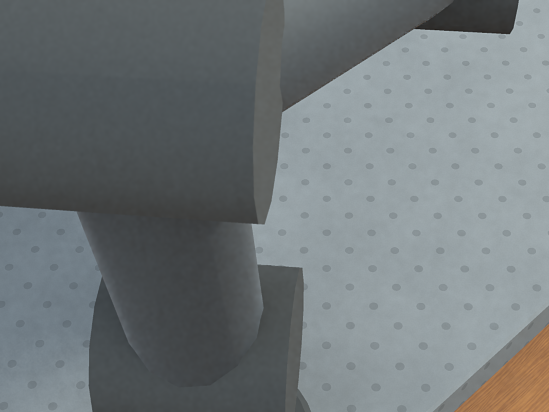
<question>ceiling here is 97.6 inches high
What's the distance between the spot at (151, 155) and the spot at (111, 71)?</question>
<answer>1.1 inches</answer>
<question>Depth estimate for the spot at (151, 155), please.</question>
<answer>14 inches</answer>
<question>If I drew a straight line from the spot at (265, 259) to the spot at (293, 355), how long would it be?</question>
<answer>8 inches</answer>
